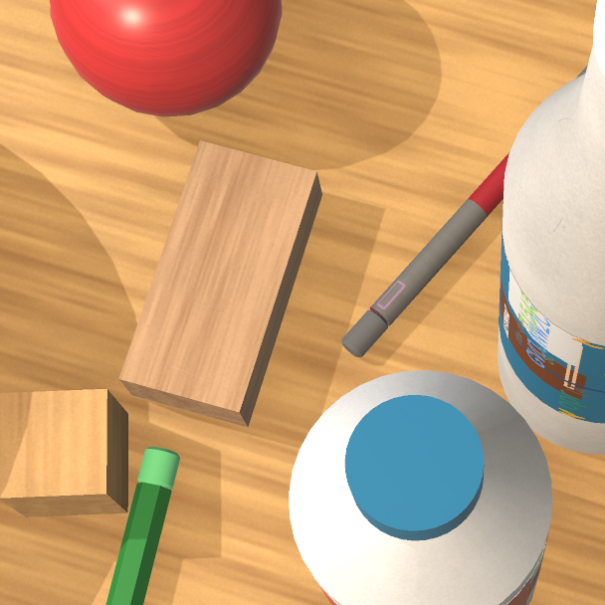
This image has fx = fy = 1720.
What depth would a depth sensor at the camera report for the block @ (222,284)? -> Depth: 50.3 centimeters.
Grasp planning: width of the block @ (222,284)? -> Probably around 3.9 centimeters.
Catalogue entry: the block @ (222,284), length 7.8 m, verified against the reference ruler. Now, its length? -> Roughly 7.8 centimeters. The 7.8 m figure must have the wrong number or unit.
